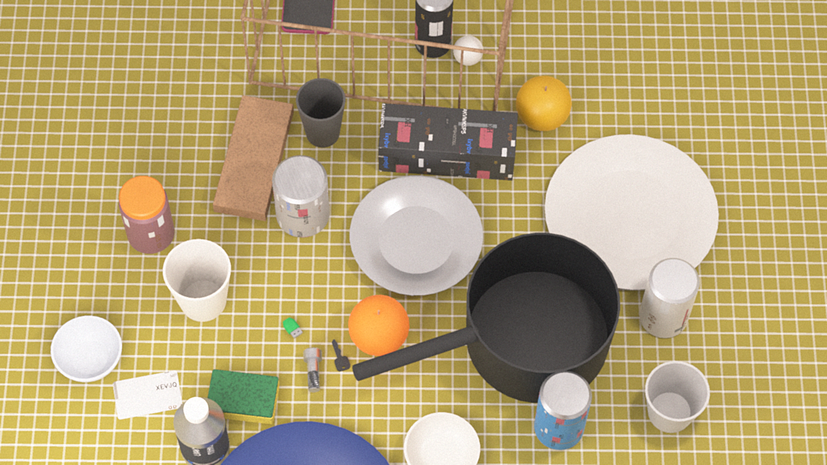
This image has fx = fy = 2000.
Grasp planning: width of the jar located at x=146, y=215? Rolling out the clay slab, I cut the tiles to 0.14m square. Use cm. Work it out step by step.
Depth ≈ 266.8 cm
Edge pixels: (123, 220), (170, 208)
Apparent size = √((170 - 123)² + (220 - 208)²) = 49 px
True size = depth × apparent size / focal length = 266.8 × 49 / 2000 = 6.5 cm
